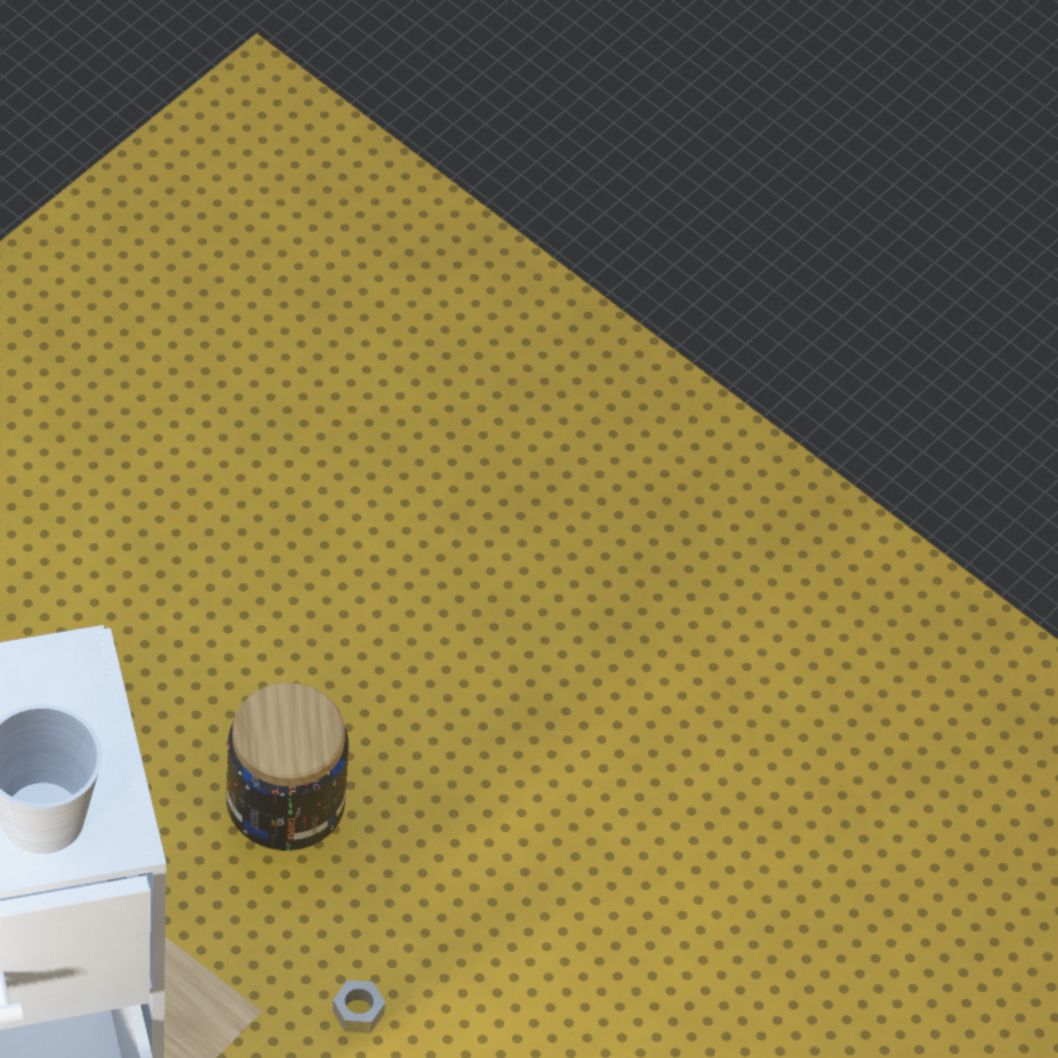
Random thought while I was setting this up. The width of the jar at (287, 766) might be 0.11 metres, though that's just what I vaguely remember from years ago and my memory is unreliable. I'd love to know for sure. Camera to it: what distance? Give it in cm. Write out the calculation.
True size: about 8.5 cm
Opposite edges: (228, 765), (348, 768)
Size in the image = sqrt((348 - 228)^2 + (768 - 765)^2) = 120 px
Focal length: about 5410 px
Depth = focal length * true size / size in the image = 5410 * 8.5 / 120 = 383.2 cm
